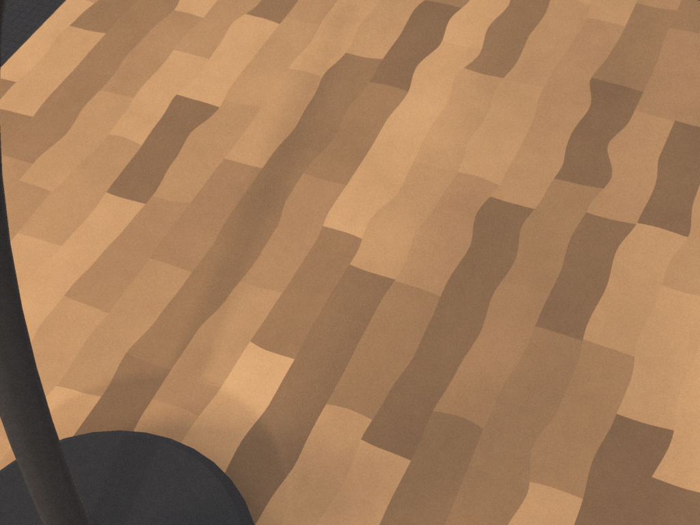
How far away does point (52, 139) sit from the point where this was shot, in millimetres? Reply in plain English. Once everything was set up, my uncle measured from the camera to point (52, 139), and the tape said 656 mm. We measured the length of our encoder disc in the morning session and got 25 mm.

According to the information above, 656 mm.

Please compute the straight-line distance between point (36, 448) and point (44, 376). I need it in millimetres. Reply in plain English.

Straight line: 168 mm.

